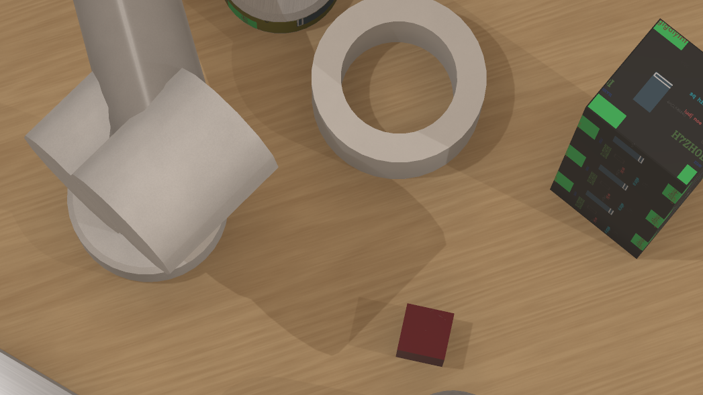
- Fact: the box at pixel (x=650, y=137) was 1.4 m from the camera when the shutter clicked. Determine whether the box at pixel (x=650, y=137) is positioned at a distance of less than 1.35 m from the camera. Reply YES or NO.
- NO
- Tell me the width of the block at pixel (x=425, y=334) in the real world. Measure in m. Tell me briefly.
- 0.03 m wide.
